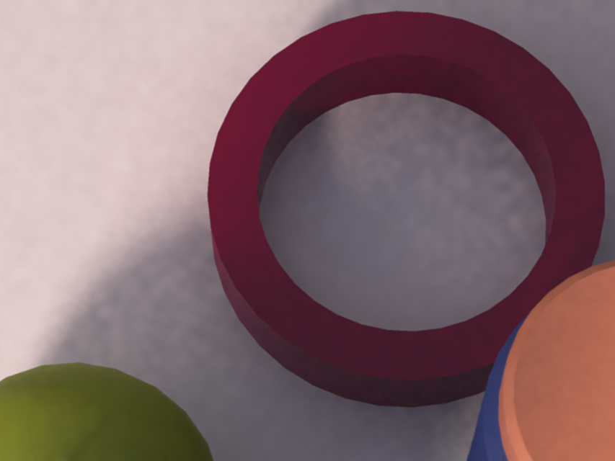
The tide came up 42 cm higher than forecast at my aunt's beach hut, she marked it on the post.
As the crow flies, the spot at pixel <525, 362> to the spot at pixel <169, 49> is 19 cm.
